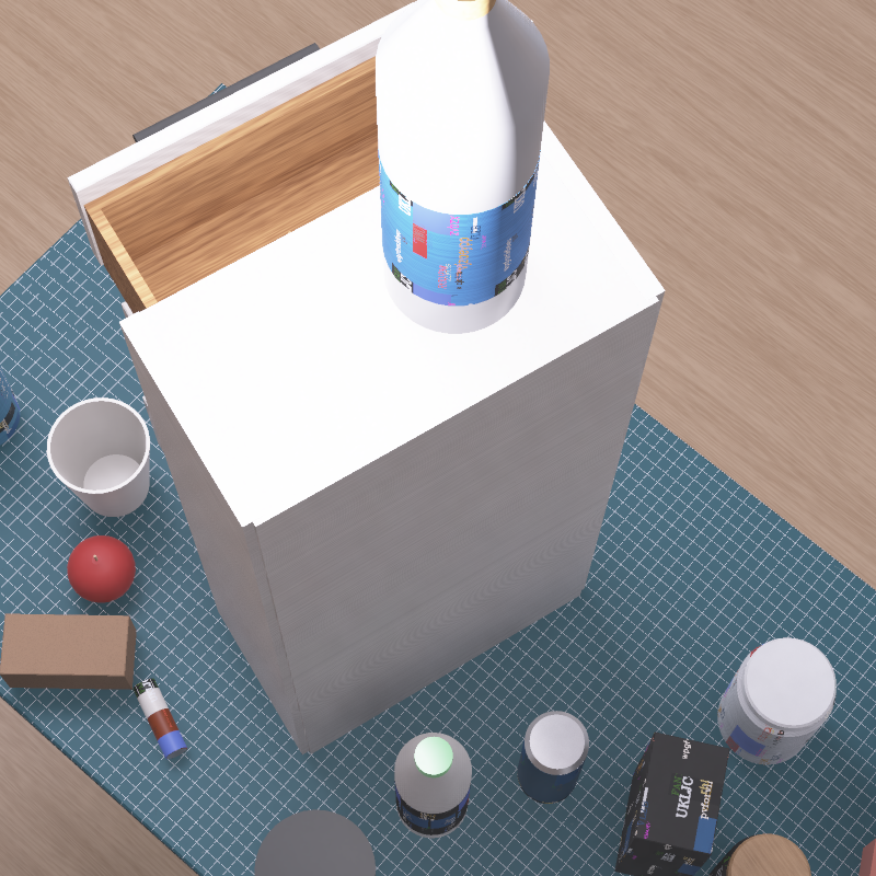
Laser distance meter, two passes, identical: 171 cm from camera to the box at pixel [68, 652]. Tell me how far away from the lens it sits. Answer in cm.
171
